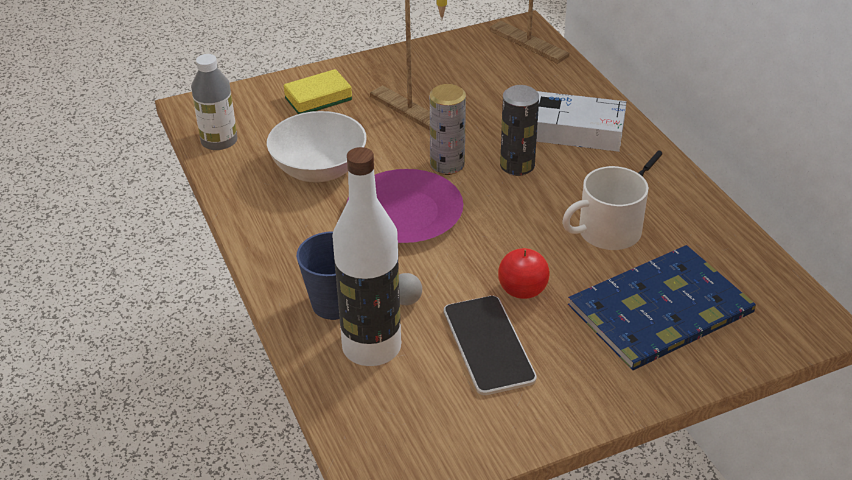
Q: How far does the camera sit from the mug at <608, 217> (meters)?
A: about 1.54 m
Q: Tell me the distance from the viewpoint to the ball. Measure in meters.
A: about 1.46 m
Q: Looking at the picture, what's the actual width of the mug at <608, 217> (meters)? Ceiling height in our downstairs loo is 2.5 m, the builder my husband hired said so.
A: about 0.1 m
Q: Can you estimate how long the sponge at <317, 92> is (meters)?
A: about 0.1 m
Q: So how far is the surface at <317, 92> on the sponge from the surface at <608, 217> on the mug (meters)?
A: about 0.56 m
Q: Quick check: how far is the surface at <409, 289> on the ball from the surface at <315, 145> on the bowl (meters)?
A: about 0.39 m
